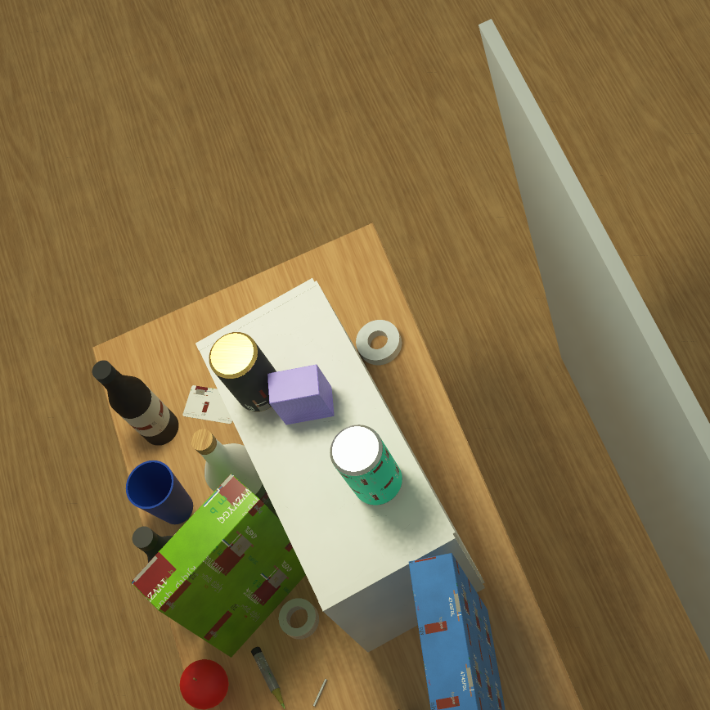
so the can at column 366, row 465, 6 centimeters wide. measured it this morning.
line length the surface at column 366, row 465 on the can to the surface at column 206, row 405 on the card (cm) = 54
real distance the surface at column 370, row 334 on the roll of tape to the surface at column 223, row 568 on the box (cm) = 47
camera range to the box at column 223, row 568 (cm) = 163
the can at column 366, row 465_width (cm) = 6
